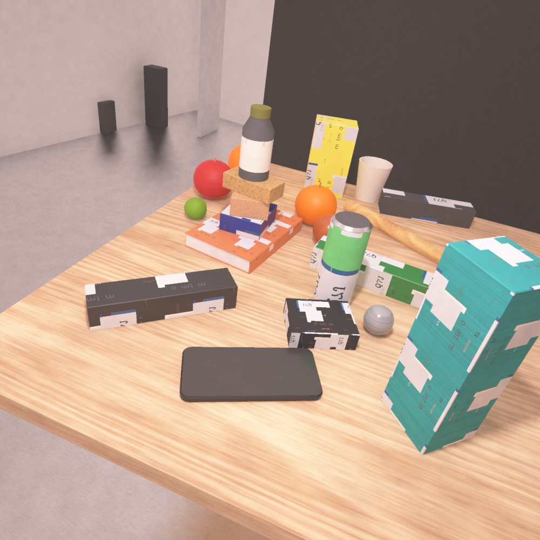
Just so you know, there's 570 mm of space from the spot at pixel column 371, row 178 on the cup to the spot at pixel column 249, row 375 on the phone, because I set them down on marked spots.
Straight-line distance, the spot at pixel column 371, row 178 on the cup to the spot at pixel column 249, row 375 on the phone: 570 mm.
